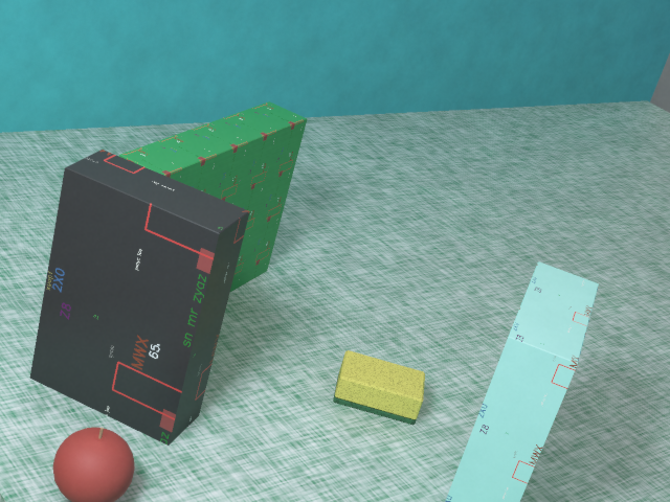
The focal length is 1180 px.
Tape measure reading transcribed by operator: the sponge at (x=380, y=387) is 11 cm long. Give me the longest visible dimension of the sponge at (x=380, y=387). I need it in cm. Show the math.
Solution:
Real size ≈ 11.0 cm (given)
Answer: 11.0 cm
